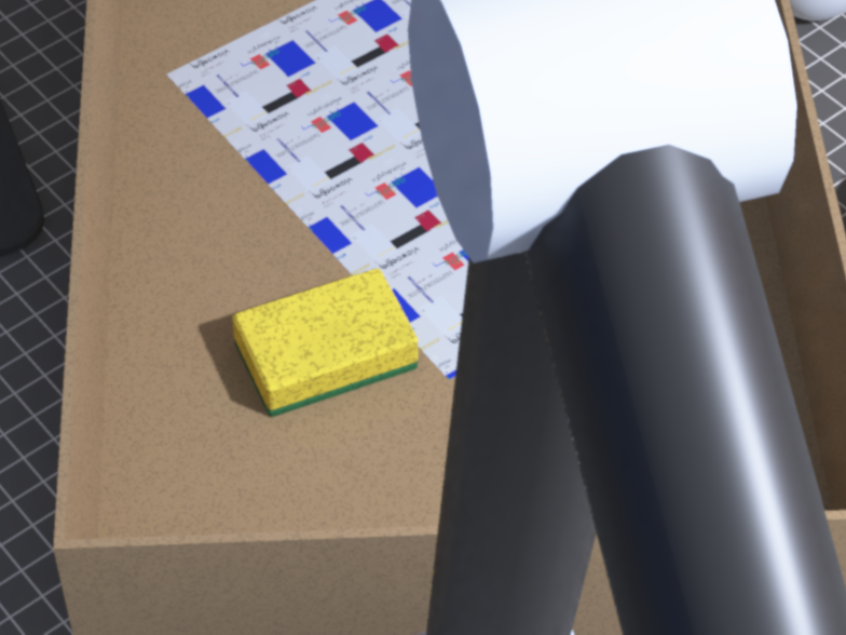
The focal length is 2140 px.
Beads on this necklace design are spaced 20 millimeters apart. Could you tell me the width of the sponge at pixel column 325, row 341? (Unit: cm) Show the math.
Distance: about 119.7 cm
Endpoints: (309, 289), (343, 393)
Apparent size = sqrt((343 - 309)^2 + (393 - 289)^2) = 109 px
Physical size = distance * apparent size / focal length = 119.7 * 109 / 2140 = 6.1 cm
